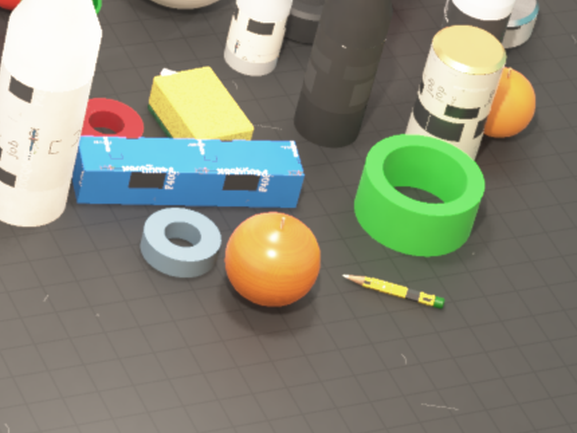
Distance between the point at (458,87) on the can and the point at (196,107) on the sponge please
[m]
0.23 m.

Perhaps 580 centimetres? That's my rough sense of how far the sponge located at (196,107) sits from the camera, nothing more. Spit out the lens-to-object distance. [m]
2.94 m.

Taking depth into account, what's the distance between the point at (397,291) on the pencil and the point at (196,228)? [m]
0.18 m.

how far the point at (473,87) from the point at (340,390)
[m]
0.33 m.

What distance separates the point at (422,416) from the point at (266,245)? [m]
0.19 m.

